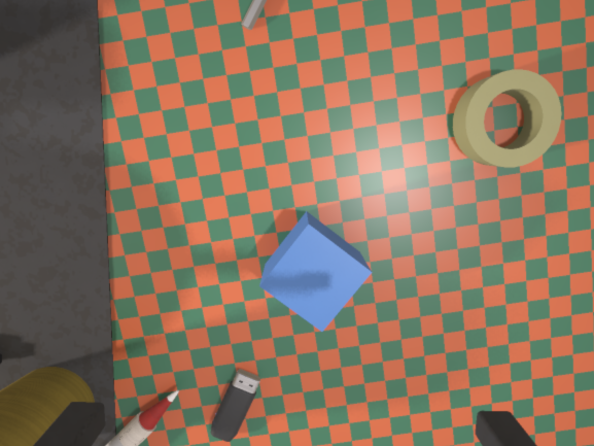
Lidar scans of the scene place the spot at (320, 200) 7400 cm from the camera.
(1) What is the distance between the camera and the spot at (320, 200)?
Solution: It looks closer to 25.2 cm, so I'd double-check that 7400 cm.
